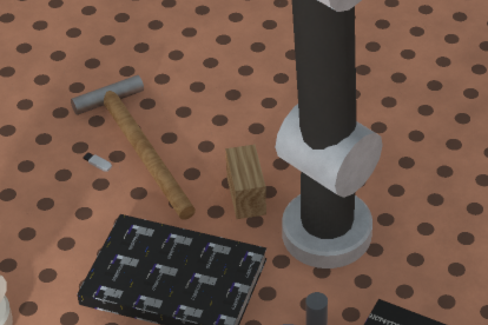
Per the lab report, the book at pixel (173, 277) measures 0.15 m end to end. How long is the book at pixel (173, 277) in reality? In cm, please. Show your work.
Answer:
Real span ≈ 15.0 cm (from the question)
Answer: 15.0 cm
